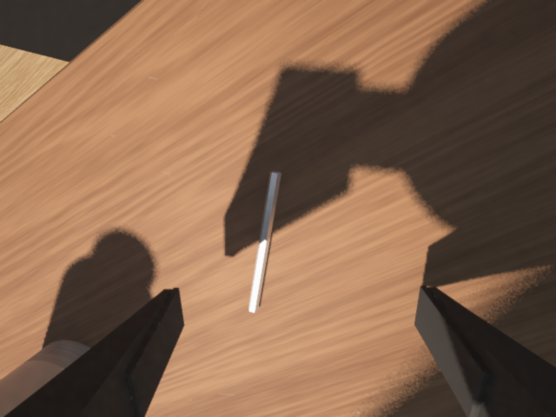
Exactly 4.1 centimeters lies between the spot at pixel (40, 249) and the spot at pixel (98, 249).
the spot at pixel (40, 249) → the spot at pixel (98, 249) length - 4.1 centimeters
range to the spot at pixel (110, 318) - 19.1 centimeters
